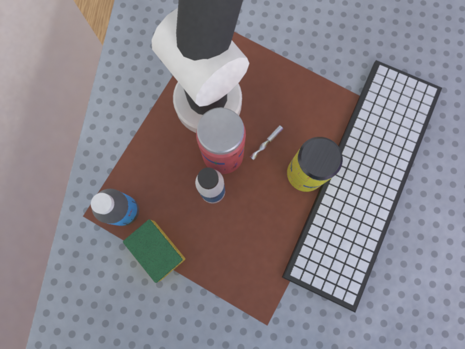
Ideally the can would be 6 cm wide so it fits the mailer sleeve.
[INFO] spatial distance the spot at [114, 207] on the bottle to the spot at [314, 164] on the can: 30.4 cm
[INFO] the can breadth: 6.1 cm
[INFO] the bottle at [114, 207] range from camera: 55.3 cm
